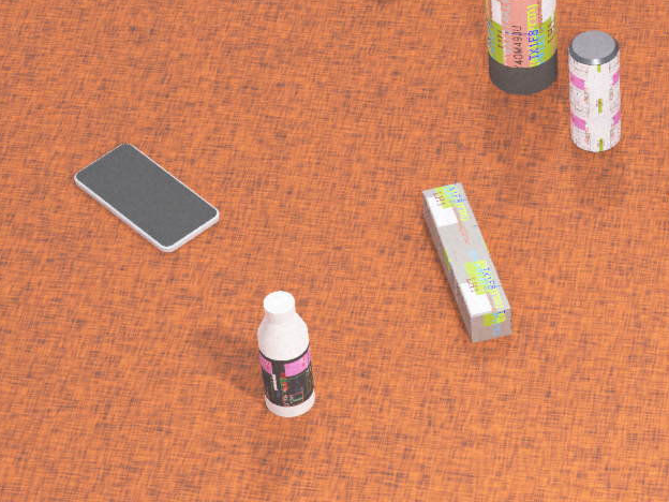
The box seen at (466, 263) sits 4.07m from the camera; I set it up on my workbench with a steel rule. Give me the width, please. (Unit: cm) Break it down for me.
Depth = 407.0 cm, as given
Opposite edges: (445, 270), (488, 254)
Span in the image = sqrt((488 - 445)^2 + (270 - 254)^2) = 46 px
Focal length: about 3410 px
Physical span = depth * span in the image / focal length = 407.0 * 46 / 3410 = 5.5 cm
